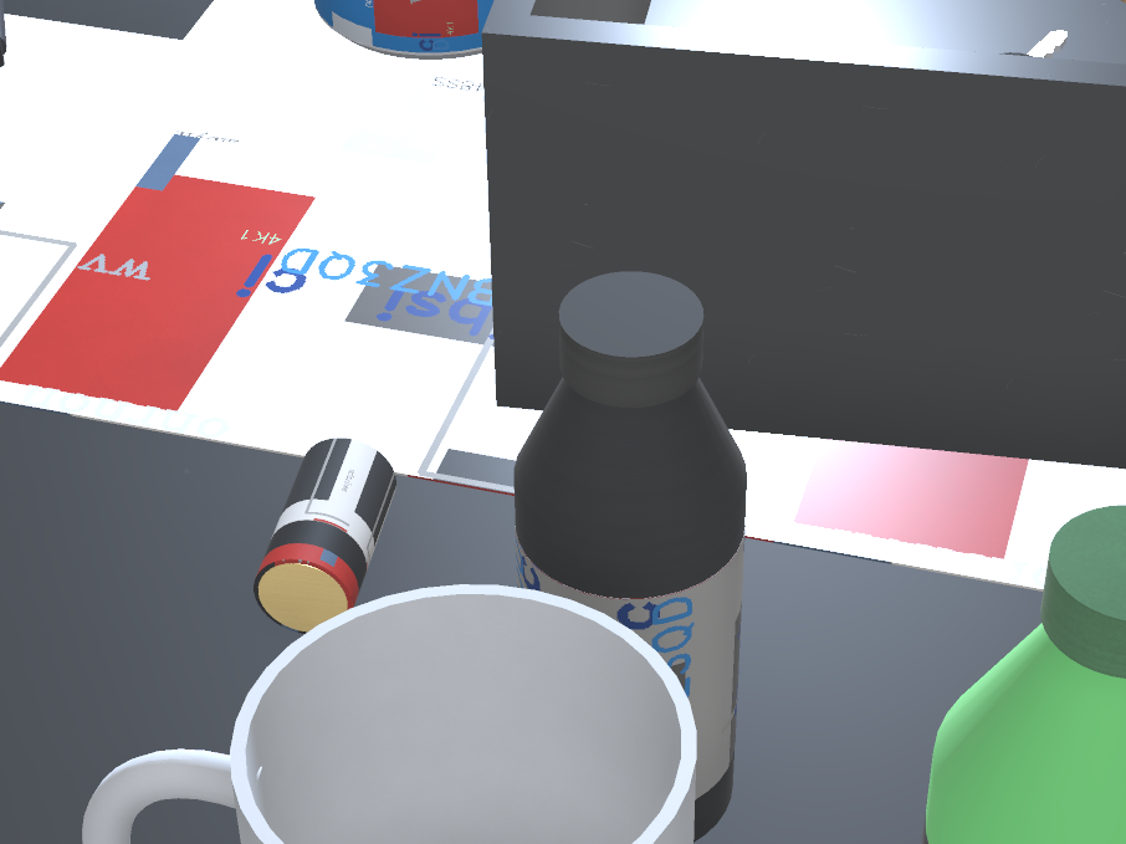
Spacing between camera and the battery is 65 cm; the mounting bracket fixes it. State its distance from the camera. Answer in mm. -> 650 millimeters.
